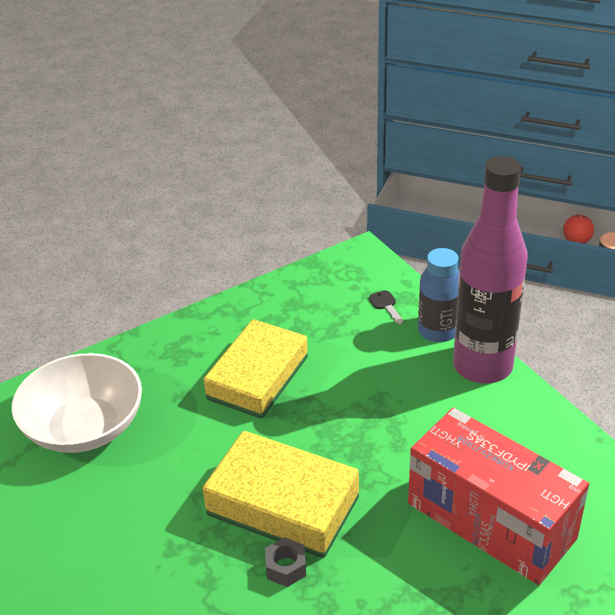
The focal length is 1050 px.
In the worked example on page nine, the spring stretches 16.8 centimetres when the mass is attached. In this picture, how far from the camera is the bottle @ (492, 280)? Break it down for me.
True size ≈ 5.7 cm
Edges: (460, 267), (524, 272)
Size in the image = √((524 − 460)² + (272 − 267)²) = 64 px
Depth = focal length × true size / size in the image = 1050 × 5.7 / 64 = 93.5 cm
